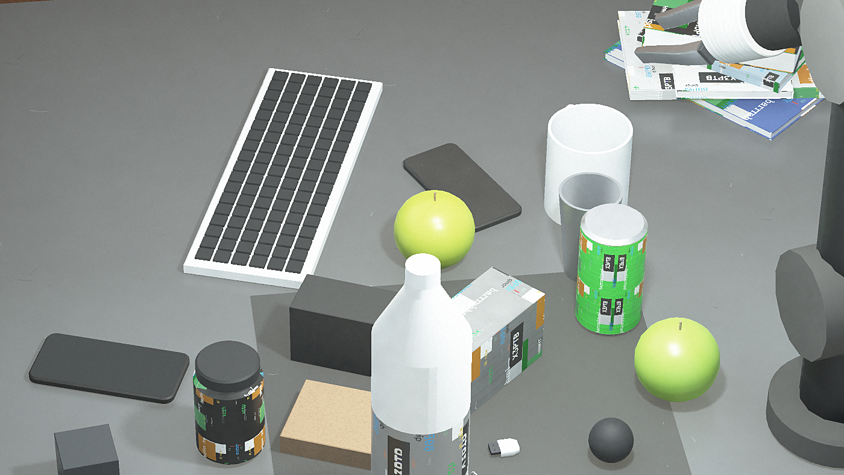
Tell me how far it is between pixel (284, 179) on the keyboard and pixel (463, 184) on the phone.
My estimate is 0.19 metres.
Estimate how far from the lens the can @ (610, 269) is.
Somewhere near 2.72 metres.
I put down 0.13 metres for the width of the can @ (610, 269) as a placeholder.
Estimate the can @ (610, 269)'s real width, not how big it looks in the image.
Looks like 0.06 metres.
